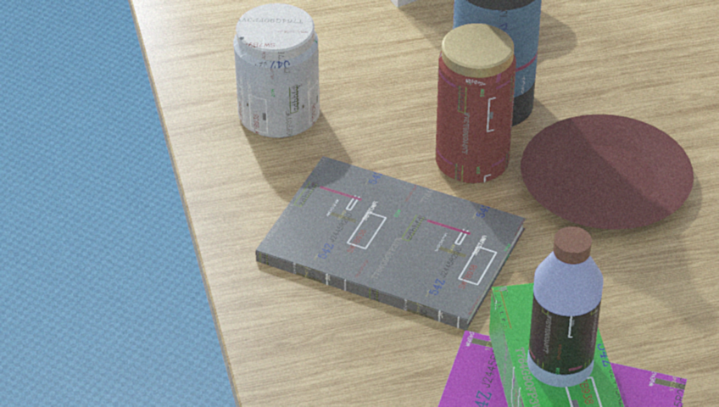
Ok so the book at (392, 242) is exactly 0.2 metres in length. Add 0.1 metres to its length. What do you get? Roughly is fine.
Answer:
0.3 metres
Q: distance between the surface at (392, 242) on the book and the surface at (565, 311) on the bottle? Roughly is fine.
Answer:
0.3 metres
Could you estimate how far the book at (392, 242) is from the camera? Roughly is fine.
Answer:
1.6 metres
